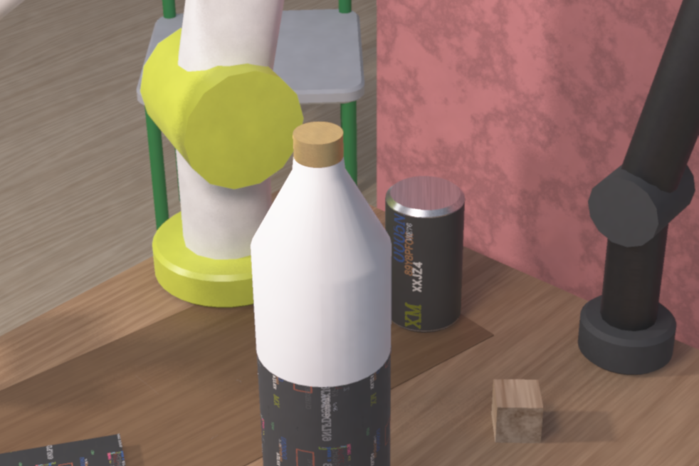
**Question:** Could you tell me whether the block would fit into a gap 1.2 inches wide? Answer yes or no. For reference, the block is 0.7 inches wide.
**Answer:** yes

